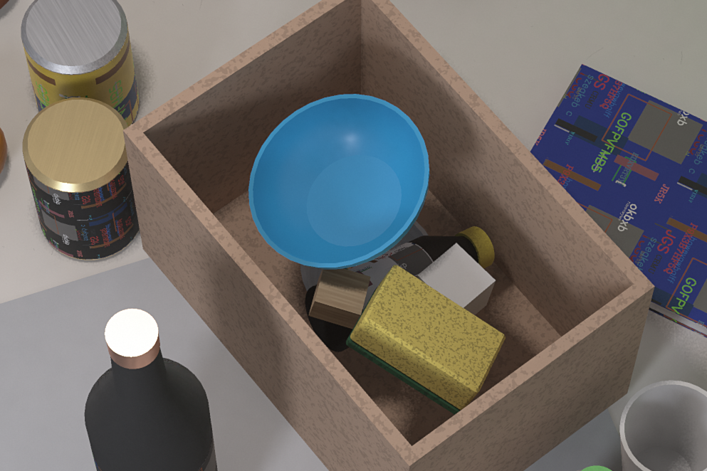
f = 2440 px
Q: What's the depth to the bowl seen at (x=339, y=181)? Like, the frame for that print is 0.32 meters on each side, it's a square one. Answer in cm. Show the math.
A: True span ≈ 12.0 cm
Endpoints: (250, 181), (428, 181)
Span in pixels = 428 − 250 = 178 px
Depth = focal length × true span ÷ span in pixels = 2440 × 12.0 ÷ 178 = 164.5 cm
